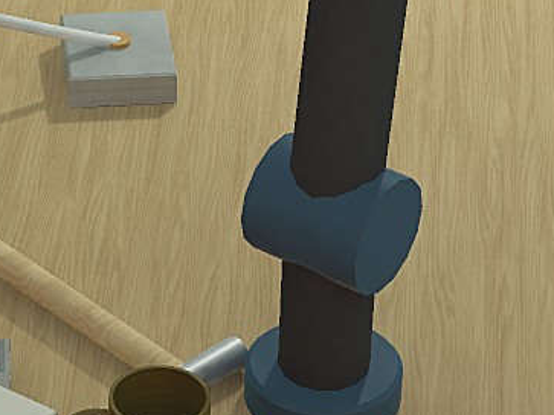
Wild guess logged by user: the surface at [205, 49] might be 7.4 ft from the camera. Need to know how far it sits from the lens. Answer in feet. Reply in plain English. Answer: Its depth is about 9 ft.
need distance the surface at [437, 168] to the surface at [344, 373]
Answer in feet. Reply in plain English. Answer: 1.1 ft or so.
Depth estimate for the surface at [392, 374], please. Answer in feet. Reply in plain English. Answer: Maybe 7.7 ft.
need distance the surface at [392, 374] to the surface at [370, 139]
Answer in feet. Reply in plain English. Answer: That's roughly 0.7 ft.
